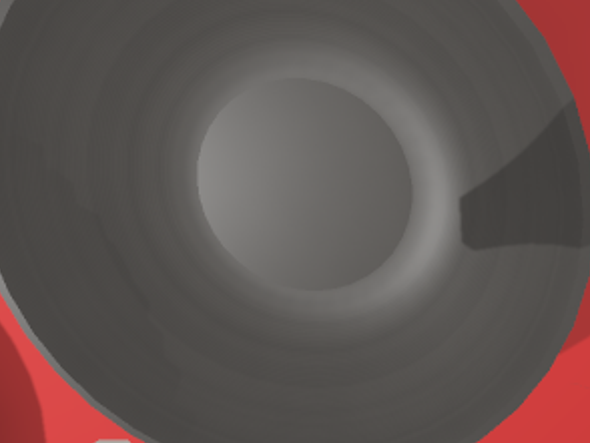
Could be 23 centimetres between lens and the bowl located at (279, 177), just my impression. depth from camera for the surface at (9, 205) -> About 18.7 centimetres.
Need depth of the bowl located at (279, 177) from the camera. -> About 19.6 centimetres.
